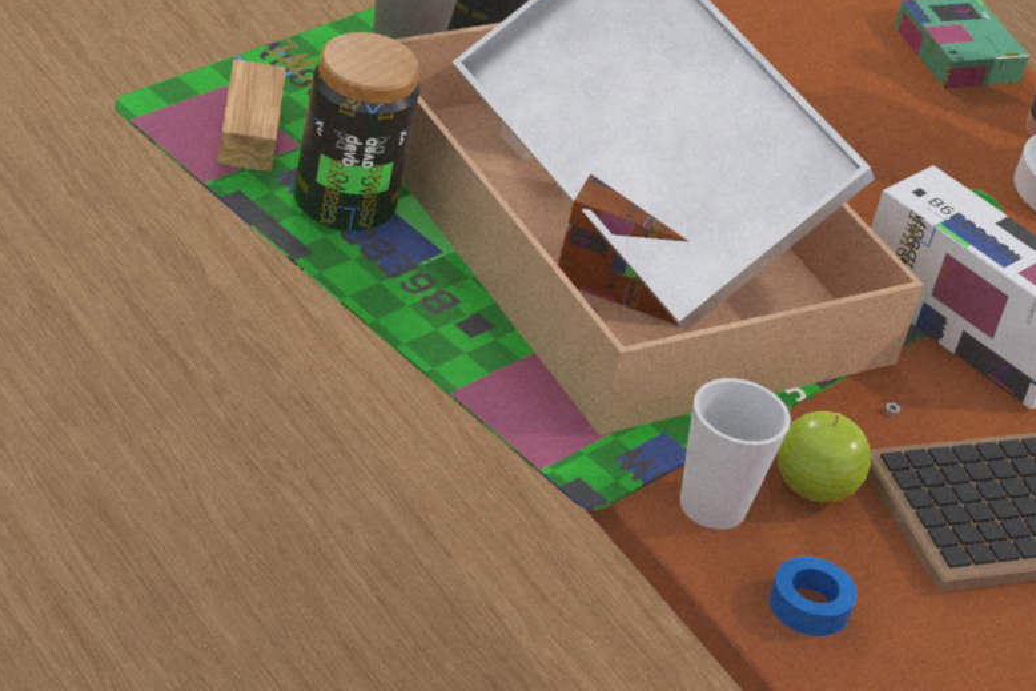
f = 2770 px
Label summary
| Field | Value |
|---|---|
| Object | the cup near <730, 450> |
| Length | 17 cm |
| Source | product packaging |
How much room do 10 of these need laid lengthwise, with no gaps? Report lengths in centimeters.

170 cm

